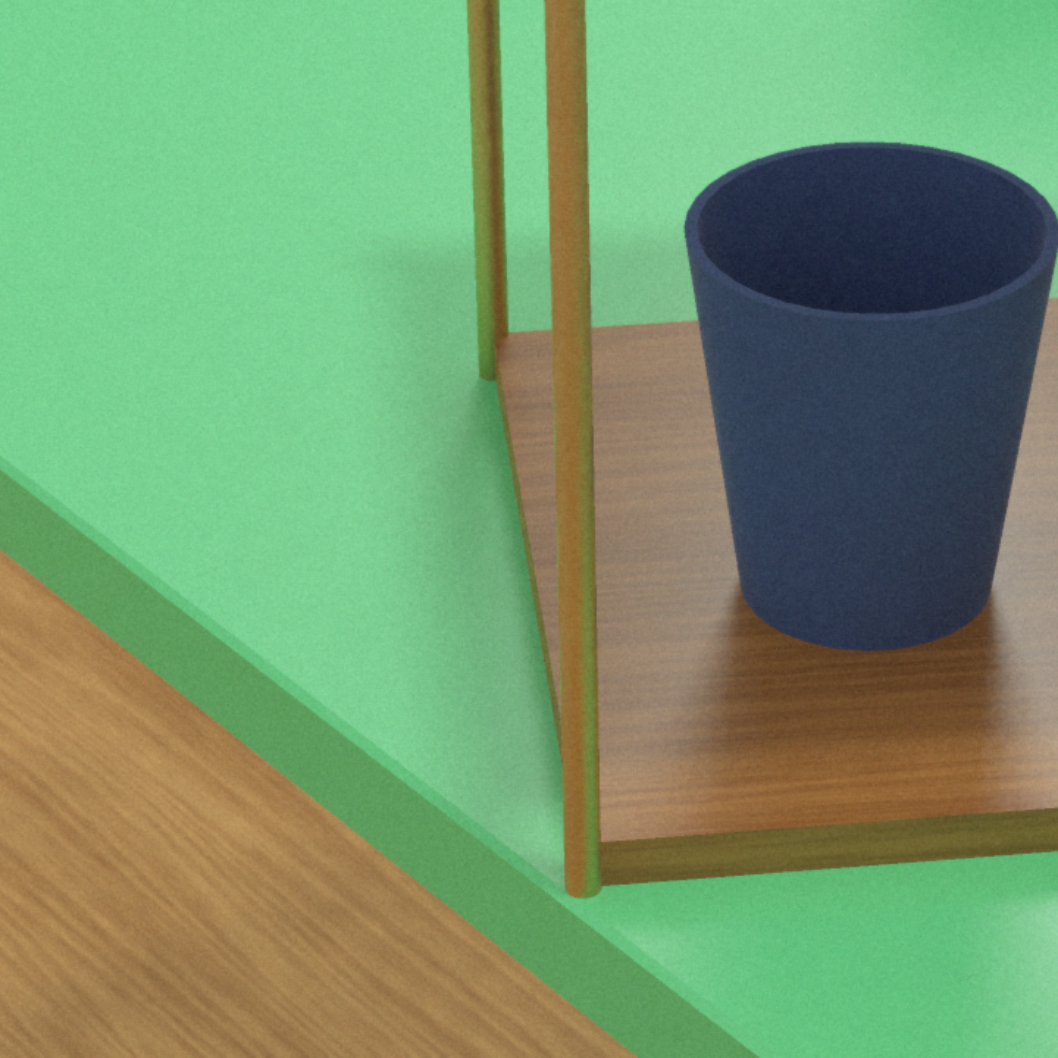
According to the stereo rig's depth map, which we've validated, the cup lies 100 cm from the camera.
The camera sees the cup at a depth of 100 cm.
